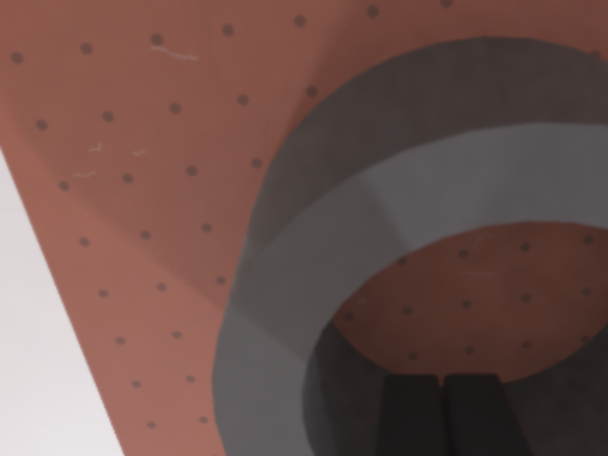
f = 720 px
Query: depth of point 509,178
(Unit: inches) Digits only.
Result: 4.1
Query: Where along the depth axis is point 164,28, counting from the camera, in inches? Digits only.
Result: 5.7
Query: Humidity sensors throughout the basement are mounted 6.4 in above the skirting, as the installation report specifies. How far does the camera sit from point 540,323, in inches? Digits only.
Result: 6.8
